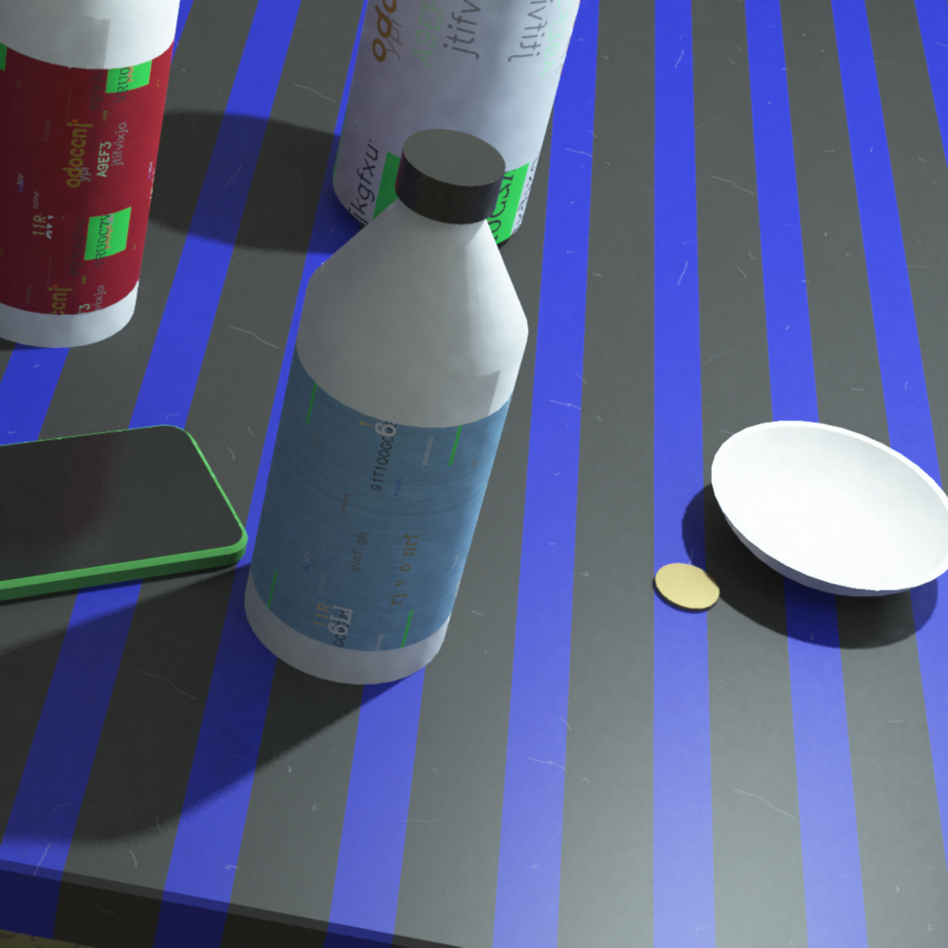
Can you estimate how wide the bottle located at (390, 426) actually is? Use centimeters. 6.7 cm
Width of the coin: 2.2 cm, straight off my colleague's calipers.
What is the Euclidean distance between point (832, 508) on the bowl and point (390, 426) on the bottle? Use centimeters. 23.3 cm
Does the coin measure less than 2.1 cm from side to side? No
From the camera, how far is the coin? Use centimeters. 76.3 cm
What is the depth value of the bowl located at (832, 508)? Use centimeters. 81.1 cm
